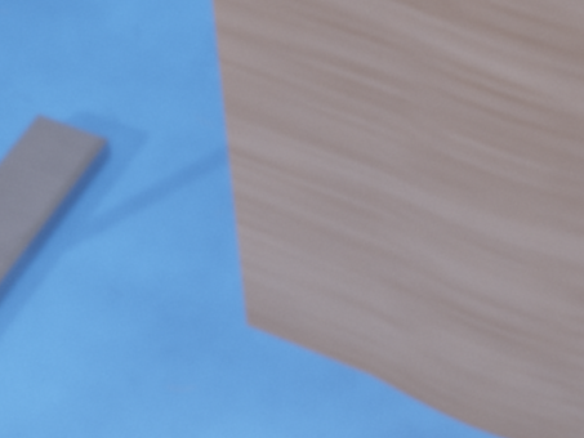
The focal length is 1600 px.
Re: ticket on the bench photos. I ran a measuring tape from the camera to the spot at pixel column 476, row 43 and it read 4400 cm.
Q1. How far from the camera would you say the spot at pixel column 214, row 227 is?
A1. 56.9 cm

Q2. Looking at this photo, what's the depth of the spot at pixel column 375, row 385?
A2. 52.4 cm

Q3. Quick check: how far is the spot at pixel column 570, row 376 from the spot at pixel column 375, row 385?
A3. 14.1 cm

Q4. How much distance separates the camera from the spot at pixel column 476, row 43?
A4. 4400 cm can't be right. It looks like about 32.1 cm.

